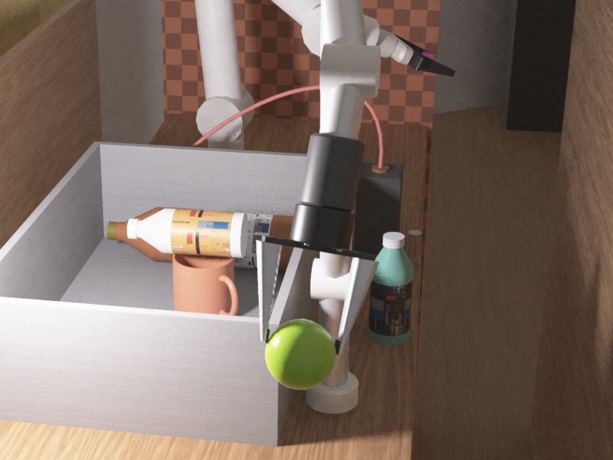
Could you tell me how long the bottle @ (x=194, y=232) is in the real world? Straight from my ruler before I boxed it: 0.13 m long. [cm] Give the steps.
Real size = 13.0 cm (from the question)
Answer: 13.0 cm
